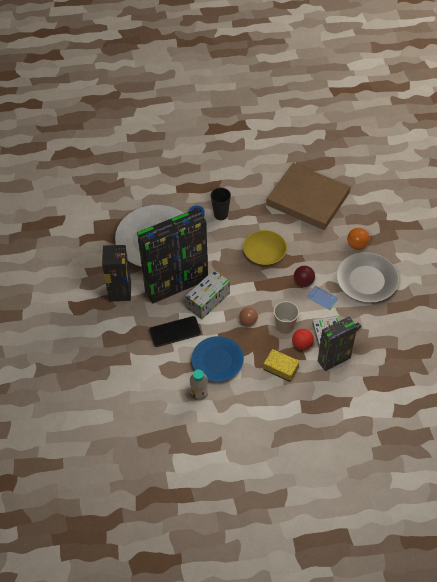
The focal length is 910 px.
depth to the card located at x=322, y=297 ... 2.82 m
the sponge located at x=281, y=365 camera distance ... 2.64 m
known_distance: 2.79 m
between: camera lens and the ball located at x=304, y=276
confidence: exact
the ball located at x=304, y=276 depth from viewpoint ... 2.79 m
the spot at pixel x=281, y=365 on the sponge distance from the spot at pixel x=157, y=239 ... 0.51 m
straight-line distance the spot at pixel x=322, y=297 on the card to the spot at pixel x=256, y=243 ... 0.29 m
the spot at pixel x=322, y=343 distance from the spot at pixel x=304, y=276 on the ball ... 0.28 m
